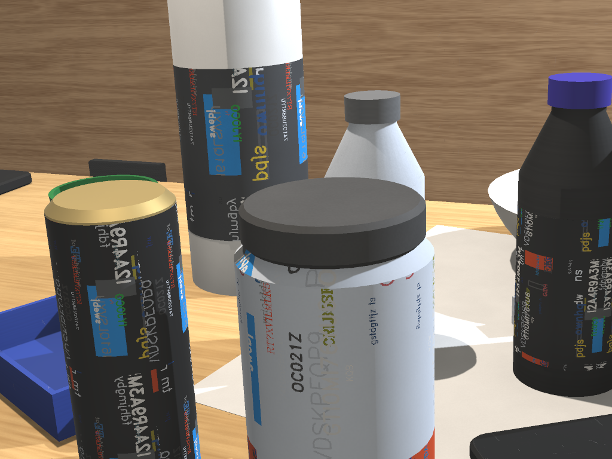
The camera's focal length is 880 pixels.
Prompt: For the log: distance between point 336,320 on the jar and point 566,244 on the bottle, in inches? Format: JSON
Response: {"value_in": 7}

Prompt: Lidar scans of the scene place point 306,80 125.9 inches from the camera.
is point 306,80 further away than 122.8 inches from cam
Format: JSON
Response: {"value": true}

